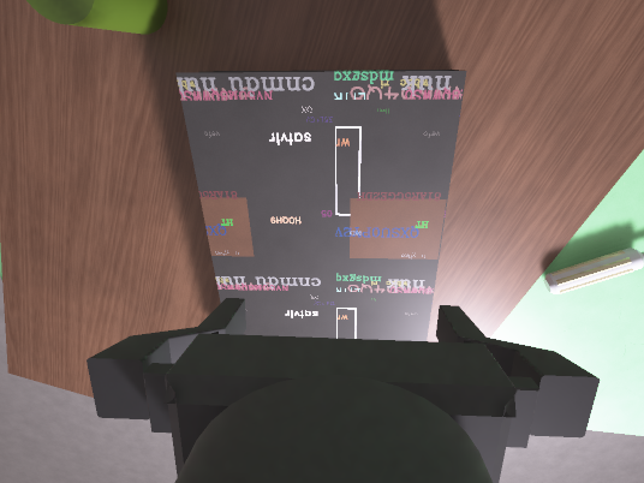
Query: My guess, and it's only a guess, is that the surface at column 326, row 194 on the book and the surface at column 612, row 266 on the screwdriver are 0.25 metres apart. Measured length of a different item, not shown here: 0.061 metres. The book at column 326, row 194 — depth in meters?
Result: 0.229 metres
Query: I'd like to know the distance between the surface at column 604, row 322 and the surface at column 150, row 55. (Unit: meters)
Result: 0.397 metres
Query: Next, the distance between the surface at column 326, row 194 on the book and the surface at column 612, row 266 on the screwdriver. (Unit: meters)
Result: 0.215 metres
